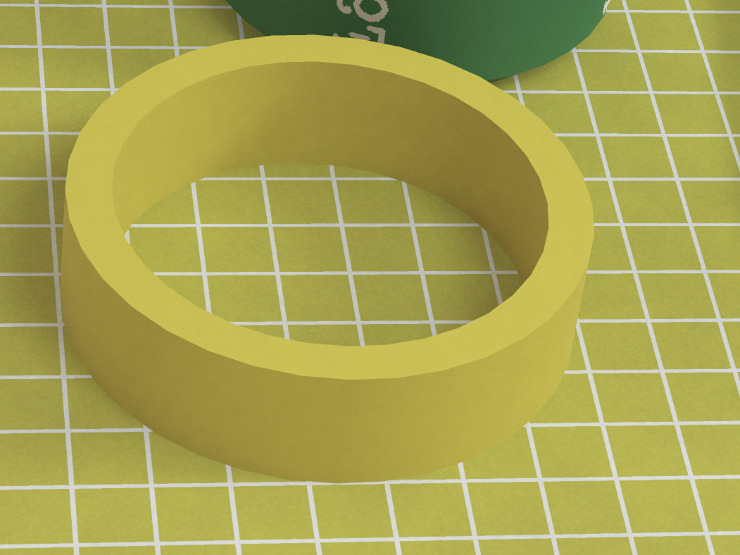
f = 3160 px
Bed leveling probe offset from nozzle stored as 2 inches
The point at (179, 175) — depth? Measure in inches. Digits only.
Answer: 22.8
